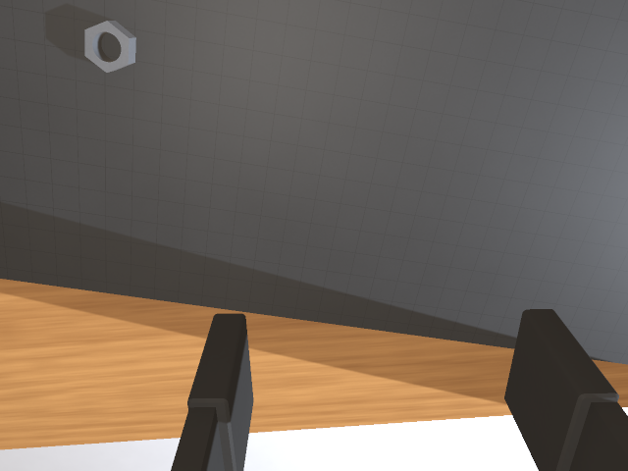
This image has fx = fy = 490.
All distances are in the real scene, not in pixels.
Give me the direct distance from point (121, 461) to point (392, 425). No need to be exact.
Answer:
0.76 meters.
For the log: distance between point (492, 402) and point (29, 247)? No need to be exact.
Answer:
0.25 meters.
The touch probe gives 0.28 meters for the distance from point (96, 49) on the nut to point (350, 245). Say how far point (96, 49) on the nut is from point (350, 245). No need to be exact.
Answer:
0.28 meters.
